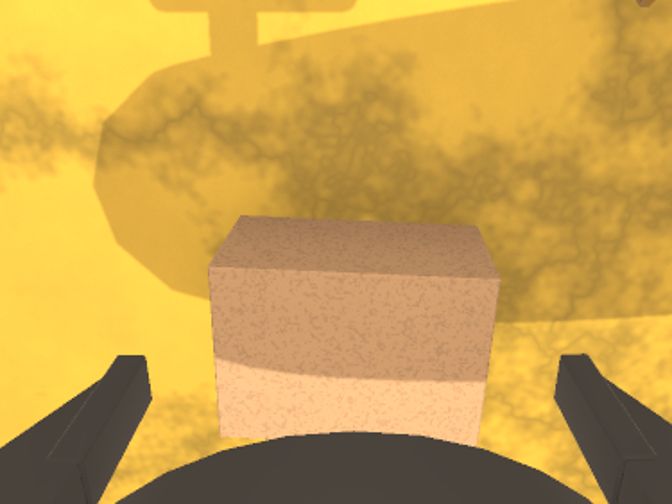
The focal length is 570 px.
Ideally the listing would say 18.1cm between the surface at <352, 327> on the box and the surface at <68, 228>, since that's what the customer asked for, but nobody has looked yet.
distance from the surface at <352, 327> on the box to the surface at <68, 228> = 15.6cm.
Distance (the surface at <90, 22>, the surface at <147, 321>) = 14.9cm.
